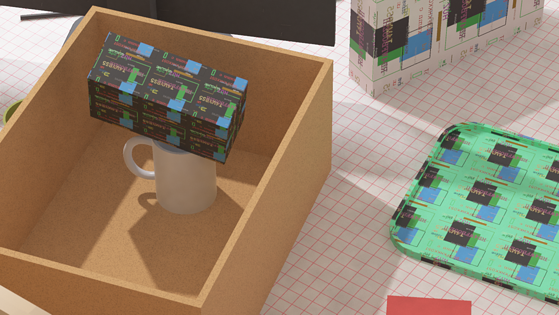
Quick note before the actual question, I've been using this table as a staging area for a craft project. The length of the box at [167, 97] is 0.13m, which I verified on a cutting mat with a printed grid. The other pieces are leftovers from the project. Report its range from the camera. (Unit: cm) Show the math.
Actual span = 13.0 cm (given)
Endpoints: (91, 70), (241, 124)
Span in the image = √((241 - 91)² + (124 - 70)²) = 159 px
Focal length ≈ 1630 px
Depth = focal length · actual span / span in the image = 1630 · 13.0 / 159 = 133.3 cm
